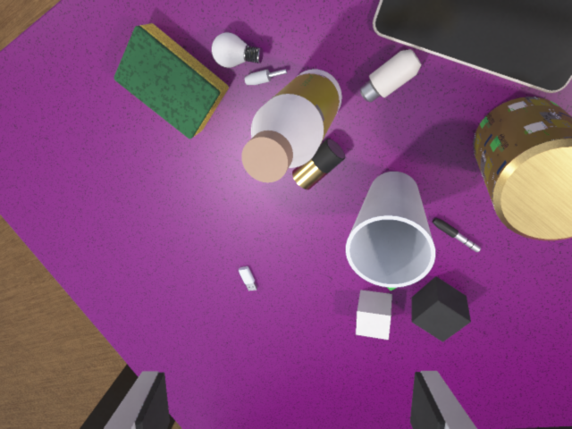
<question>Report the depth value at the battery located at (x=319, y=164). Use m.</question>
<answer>0.379 meters</answer>
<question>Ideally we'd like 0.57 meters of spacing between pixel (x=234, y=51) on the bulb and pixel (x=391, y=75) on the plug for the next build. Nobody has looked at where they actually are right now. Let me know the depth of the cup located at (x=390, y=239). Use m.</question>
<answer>0.374 meters</answer>
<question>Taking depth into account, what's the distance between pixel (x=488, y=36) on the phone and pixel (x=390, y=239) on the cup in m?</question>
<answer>0.185 meters</answer>
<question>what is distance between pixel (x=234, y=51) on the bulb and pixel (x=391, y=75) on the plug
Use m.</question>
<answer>0.136 meters</answer>
